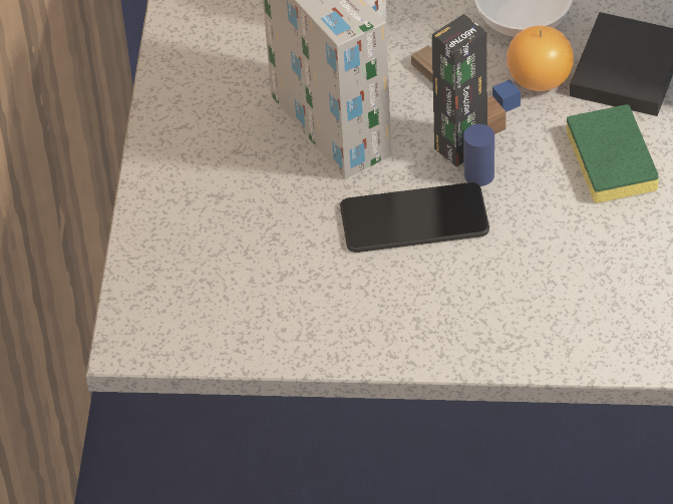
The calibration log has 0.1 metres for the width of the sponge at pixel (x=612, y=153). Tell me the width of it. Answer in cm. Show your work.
Actual size ≈ 10.0 cm (from the question)
So the width is 10.0 cm.
